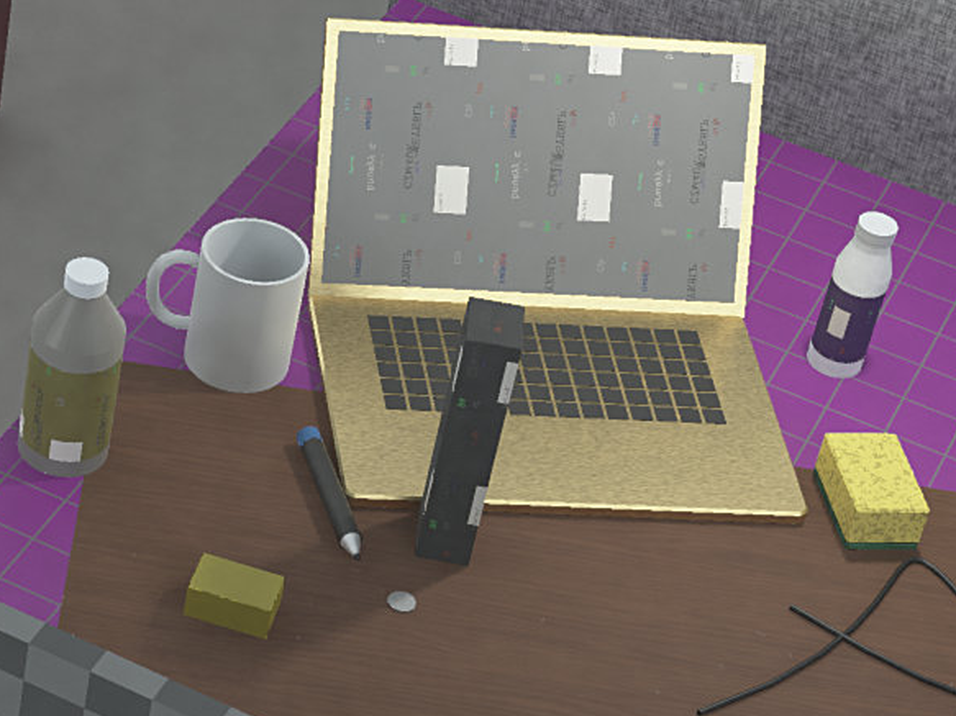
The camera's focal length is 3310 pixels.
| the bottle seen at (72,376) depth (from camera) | 2.33 metres |
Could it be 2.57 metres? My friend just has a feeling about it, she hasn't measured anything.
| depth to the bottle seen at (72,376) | 2.33 metres |
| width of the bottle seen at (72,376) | 0.06 metres |
